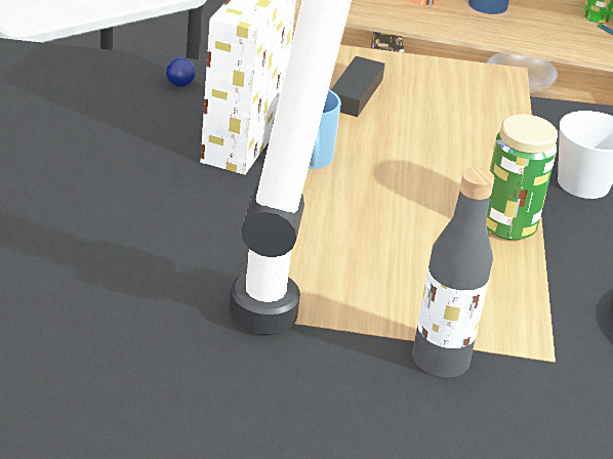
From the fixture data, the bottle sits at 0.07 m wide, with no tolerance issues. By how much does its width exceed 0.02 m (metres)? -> 0.05 m
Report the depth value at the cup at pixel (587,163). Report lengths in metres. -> ~1.91 m
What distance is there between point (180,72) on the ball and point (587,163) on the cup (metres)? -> ~0.64 m
